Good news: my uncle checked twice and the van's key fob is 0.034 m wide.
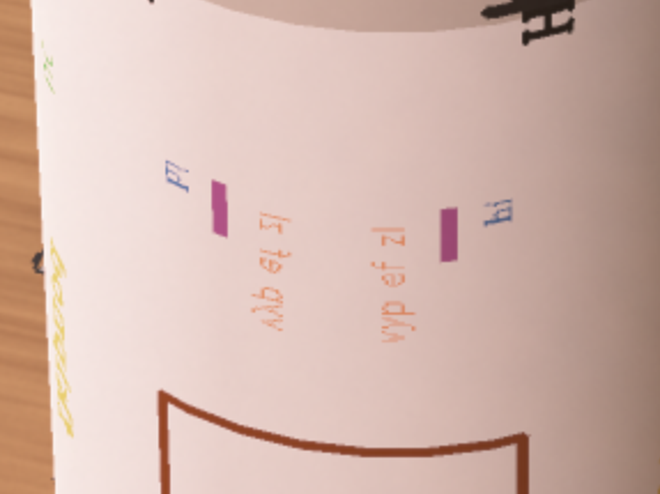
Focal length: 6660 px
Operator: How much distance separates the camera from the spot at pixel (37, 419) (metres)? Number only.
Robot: 0.691
